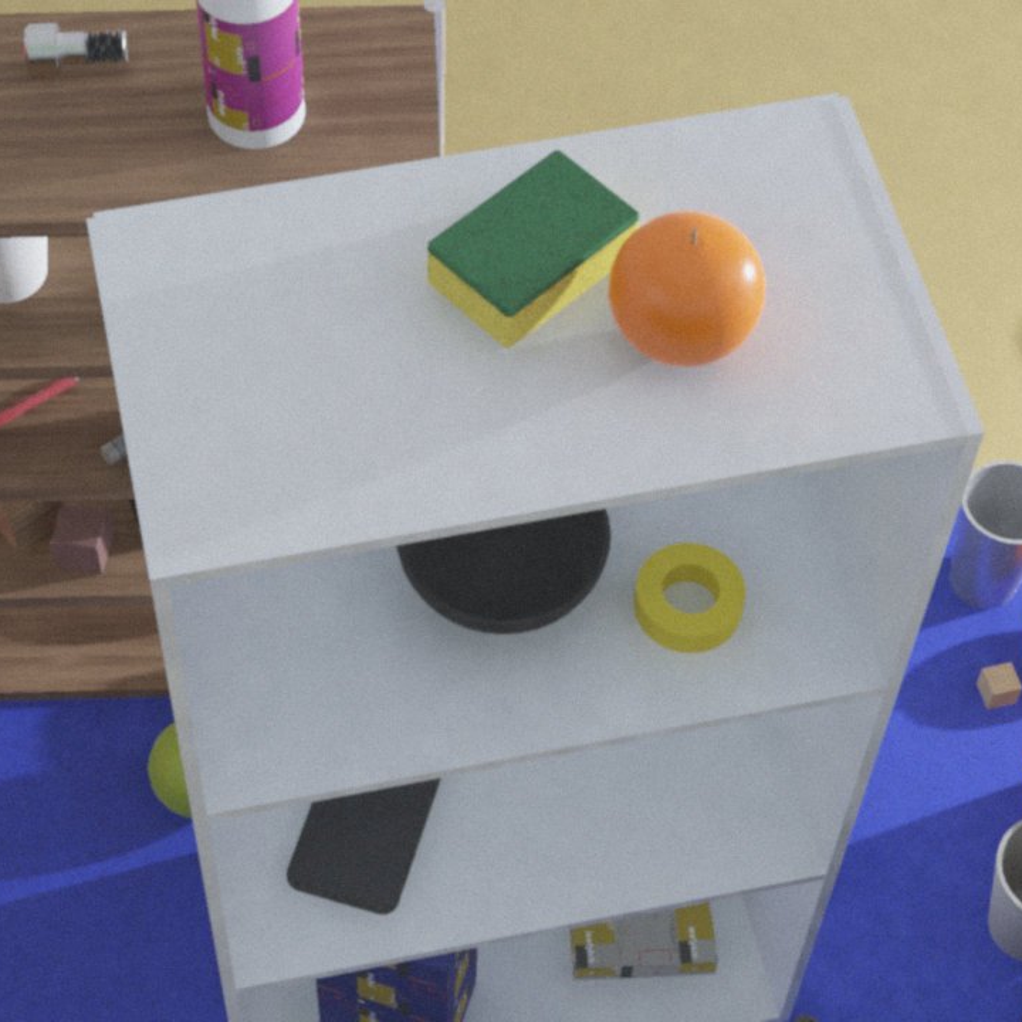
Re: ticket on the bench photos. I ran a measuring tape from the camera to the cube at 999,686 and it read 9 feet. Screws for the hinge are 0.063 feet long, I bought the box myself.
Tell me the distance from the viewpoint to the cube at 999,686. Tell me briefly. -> 9 feet.
